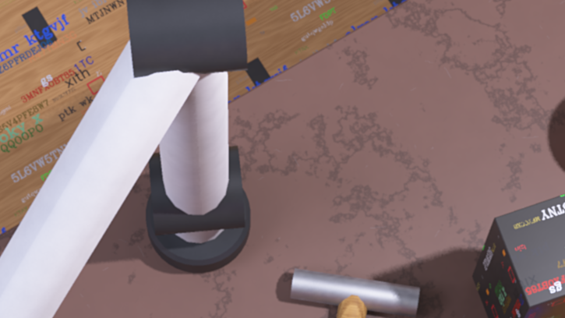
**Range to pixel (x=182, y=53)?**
5.2ft.

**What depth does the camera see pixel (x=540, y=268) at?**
6.3ft.

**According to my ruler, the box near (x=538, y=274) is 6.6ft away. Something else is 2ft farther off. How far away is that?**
8.6ft.

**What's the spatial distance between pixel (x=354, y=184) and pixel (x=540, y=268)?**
0.9ft.

